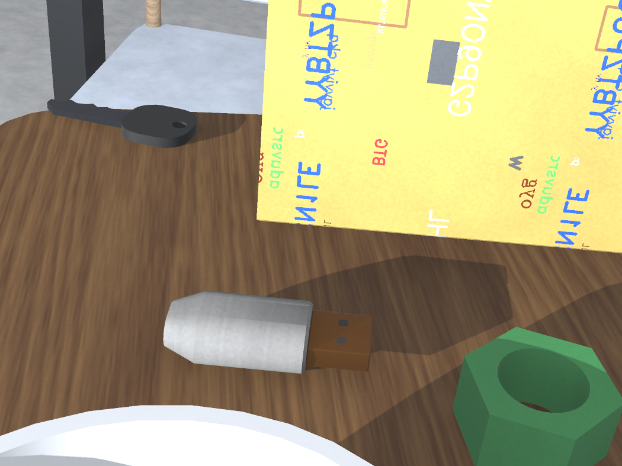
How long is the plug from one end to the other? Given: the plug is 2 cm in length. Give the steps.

Real size = 2.0 cm, as given
So the length is 2.0 cm.
